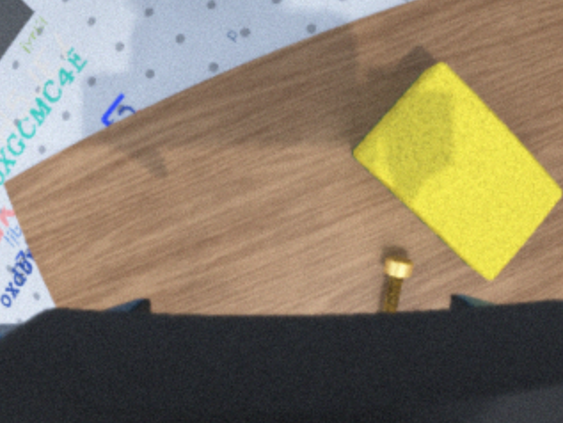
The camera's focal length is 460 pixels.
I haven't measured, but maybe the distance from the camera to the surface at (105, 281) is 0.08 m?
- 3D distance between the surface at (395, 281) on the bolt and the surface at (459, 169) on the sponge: 0.07 m
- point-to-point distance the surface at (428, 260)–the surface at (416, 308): 0.03 m
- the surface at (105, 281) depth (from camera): 0.25 m
